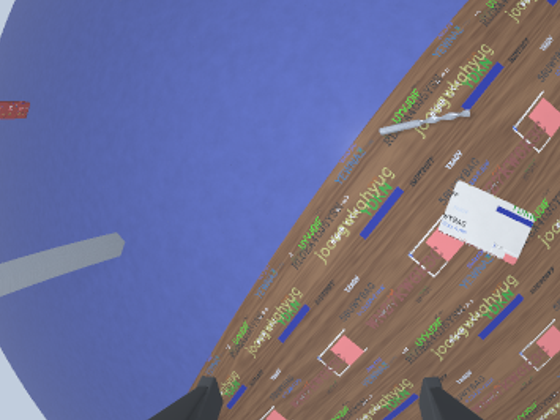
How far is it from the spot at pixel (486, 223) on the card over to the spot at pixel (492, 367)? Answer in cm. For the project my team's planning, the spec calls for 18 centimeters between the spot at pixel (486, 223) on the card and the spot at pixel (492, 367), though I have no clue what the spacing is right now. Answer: approximately 15.8 centimeters
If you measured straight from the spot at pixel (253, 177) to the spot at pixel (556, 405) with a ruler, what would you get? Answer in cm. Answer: approximately 122.8 centimeters
